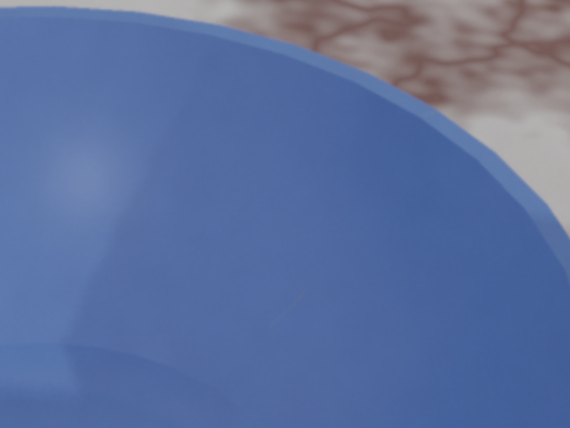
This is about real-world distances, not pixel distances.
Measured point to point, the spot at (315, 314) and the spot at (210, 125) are 1.2 inches apart.
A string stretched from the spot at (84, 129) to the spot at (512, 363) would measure 2.9 inches.
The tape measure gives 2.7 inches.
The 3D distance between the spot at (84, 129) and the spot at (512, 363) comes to 2.7 inches.
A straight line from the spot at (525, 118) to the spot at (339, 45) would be 1.4 inches long.
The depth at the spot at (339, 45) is 10.6 inches.
